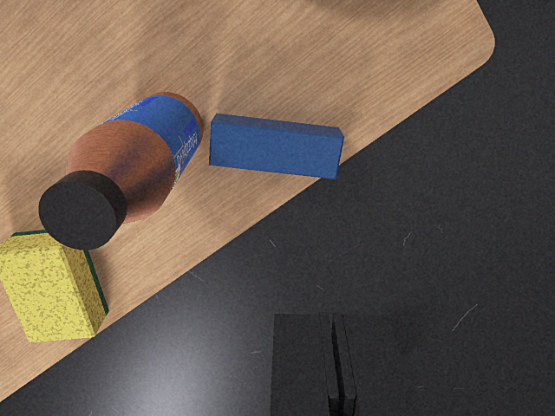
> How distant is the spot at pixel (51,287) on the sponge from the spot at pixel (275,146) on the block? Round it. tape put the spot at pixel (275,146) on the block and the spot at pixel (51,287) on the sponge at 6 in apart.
6 in
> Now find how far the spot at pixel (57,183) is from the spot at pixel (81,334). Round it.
7 in
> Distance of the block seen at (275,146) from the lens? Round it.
8 in
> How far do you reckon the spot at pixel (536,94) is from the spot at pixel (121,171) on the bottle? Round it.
8 in
